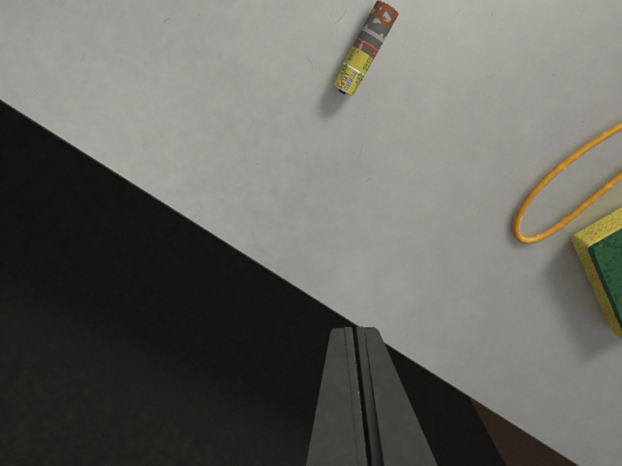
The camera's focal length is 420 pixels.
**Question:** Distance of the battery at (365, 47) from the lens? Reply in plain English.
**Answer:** In camera coordinates, the battery at (365, 47) has a depth of 232 mm.

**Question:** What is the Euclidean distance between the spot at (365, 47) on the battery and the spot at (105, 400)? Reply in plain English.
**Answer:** As the crow flies, the spot at (365, 47) on the battery to the spot at (105, 400) is 466 mm.

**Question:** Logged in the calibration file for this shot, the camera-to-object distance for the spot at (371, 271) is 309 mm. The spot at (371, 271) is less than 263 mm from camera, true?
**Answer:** no

